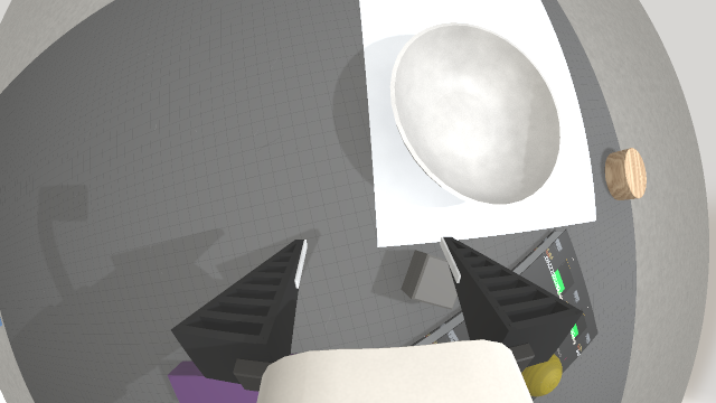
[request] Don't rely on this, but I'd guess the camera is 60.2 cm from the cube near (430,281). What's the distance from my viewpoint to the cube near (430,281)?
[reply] 18 cm
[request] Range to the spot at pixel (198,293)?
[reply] 19.5 cm
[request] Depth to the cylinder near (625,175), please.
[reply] 20.9 cm
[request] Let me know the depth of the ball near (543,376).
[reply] 16 cm
